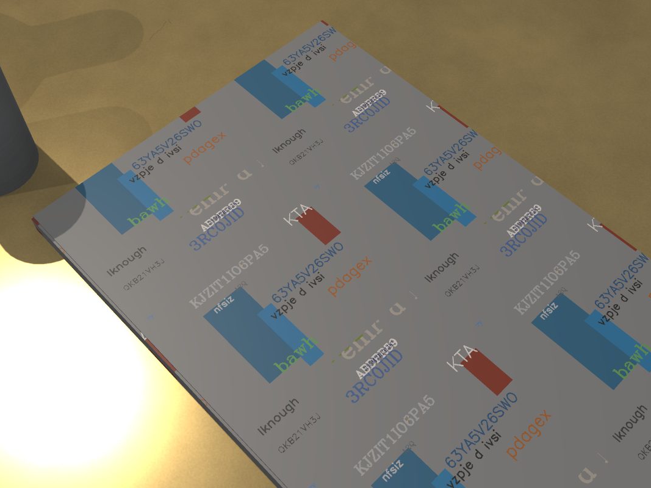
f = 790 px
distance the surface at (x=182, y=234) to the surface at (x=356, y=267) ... 7 centimeters.
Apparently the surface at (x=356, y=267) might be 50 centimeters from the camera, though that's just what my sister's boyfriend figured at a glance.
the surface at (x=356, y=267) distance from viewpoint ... 31 centimeters.
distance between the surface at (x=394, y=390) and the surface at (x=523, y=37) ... 20 centimeters.
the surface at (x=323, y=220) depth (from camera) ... 32 centimeters.
